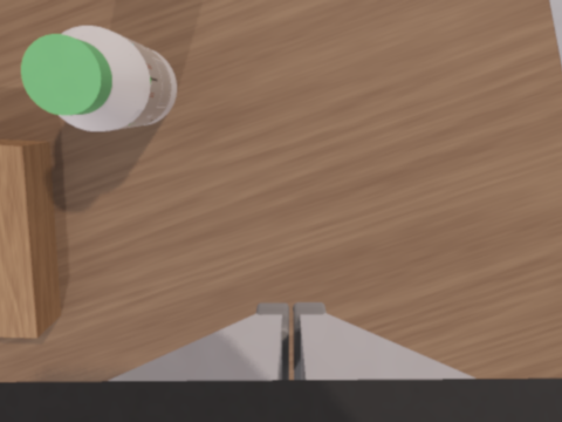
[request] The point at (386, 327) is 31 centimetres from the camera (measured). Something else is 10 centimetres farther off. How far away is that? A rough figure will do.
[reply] It works out to 41 centimetres.
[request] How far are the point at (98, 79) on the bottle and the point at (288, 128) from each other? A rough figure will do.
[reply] I get 13 centimetres.
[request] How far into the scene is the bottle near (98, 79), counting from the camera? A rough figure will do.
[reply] The depth is 18 centimetres.
